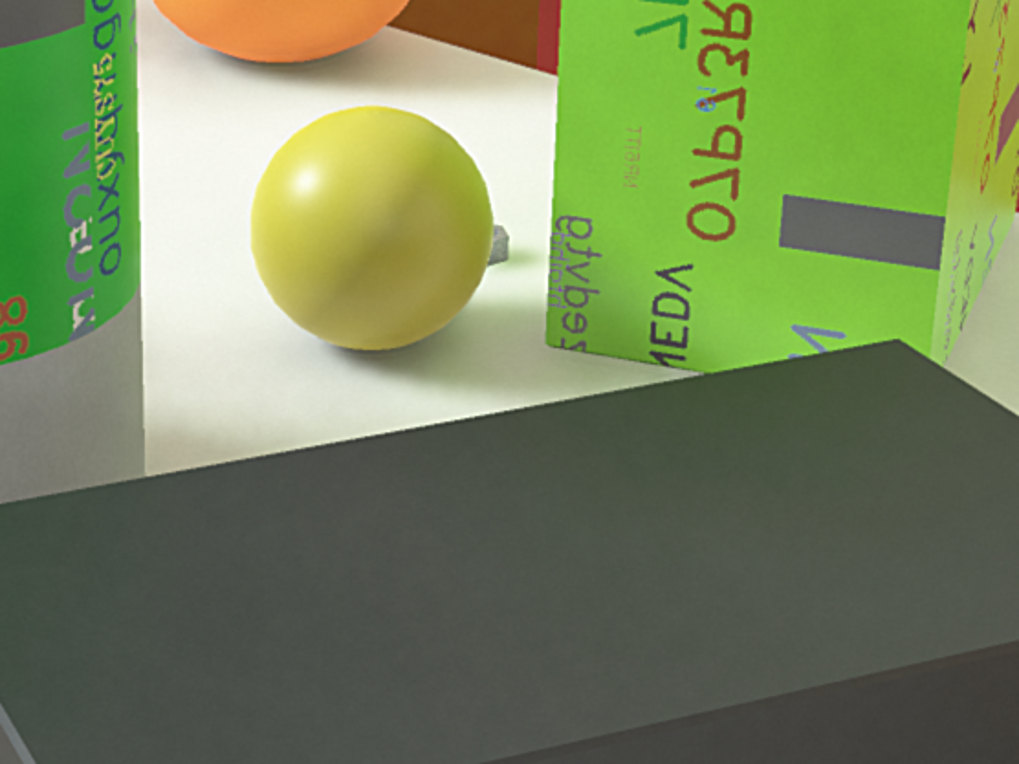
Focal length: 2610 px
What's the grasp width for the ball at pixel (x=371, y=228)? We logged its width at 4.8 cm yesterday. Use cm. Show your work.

Actual size = 4.8 cm (from the question)
Answer: 4.8 cm
